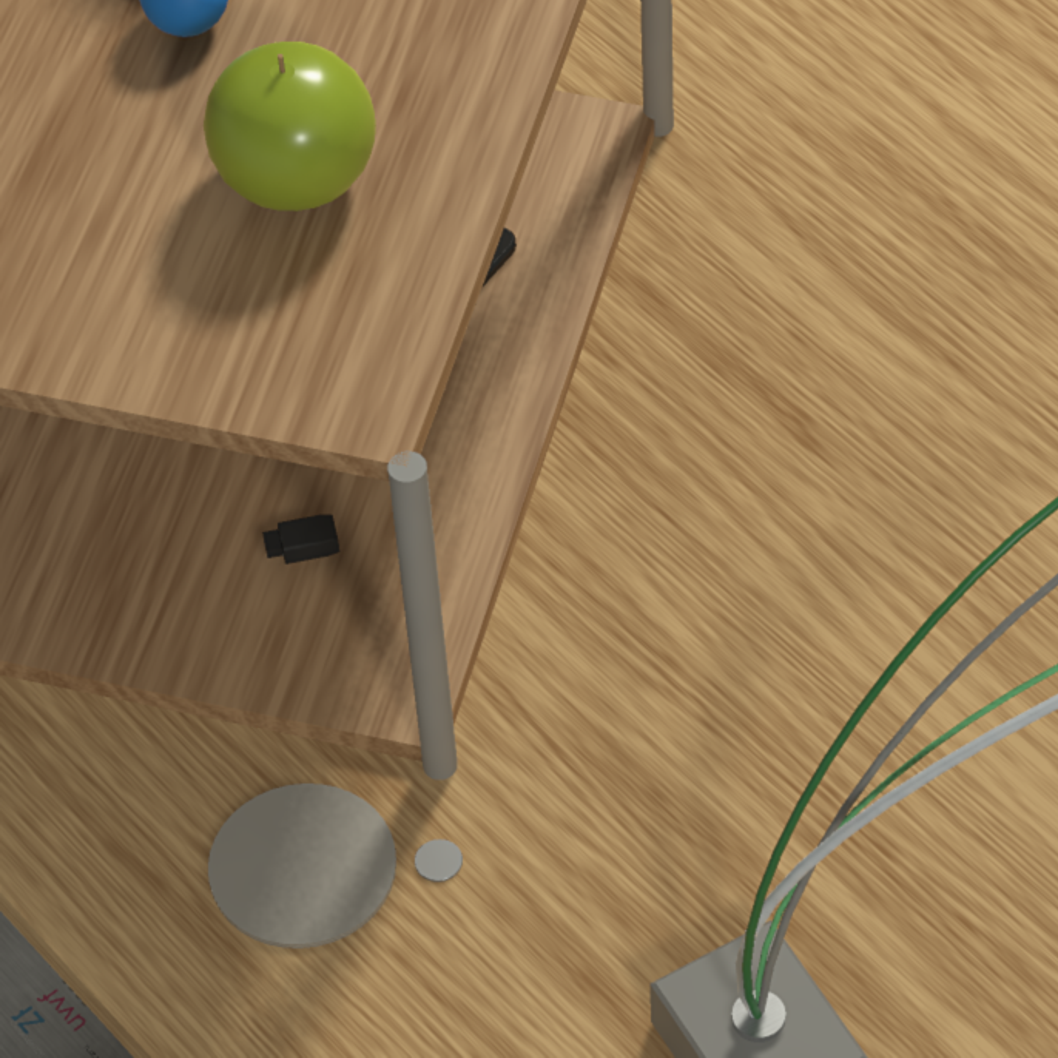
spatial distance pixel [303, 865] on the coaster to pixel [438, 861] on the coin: 0.07 metres.
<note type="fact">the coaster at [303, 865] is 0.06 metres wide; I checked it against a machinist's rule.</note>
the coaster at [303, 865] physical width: 0.06 metres.
